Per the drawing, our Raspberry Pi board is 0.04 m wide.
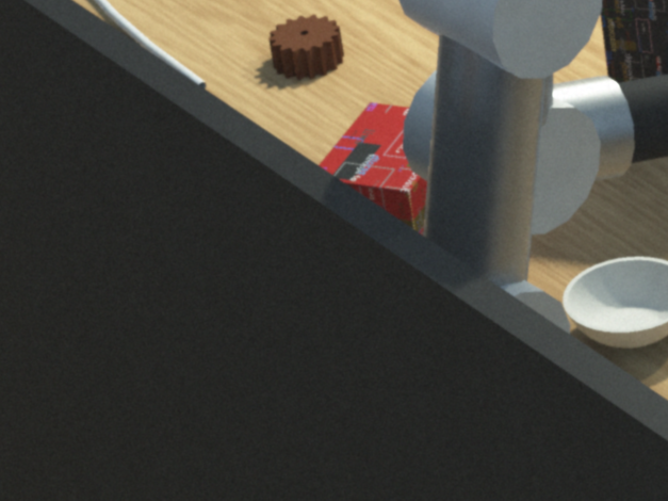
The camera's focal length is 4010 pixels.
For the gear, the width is 0.05 m.
